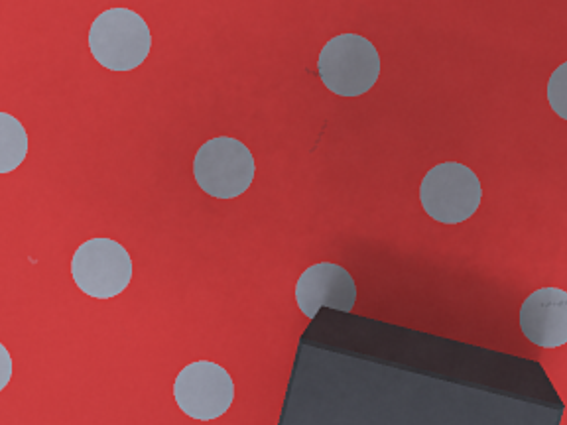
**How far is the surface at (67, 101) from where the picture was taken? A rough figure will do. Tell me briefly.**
The surface at (67, 101) is at a depth of 28 cm.

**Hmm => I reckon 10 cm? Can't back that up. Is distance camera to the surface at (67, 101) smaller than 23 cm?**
no

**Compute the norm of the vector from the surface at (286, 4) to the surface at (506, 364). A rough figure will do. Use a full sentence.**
The segment joining the surface at (286, 4) and the surface at (506, 364) has a length of 9 cm.

